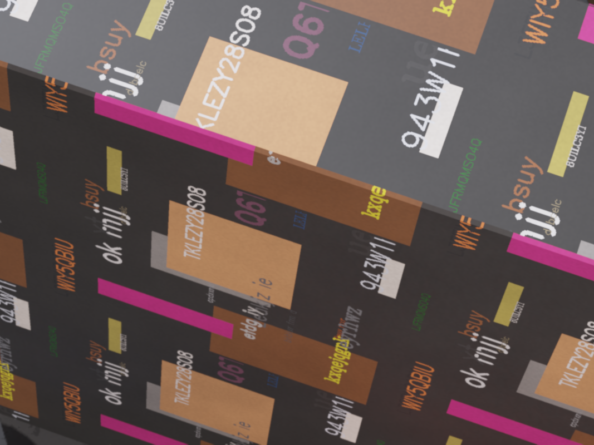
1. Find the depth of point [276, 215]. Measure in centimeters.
45 cm
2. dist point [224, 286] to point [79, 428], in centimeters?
13 cm
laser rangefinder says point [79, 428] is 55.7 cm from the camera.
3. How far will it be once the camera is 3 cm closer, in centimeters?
52.7 cm
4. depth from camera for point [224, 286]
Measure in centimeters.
45.2 cm
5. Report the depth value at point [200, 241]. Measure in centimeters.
43.7 cm
